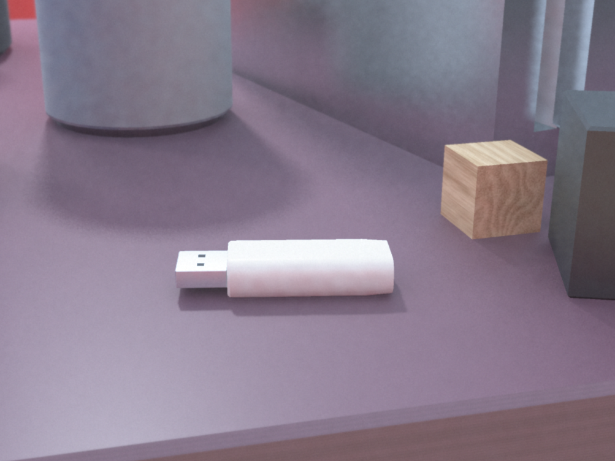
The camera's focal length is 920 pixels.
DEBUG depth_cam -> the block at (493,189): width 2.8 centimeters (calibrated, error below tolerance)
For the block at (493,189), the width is 2.8 centimeters.
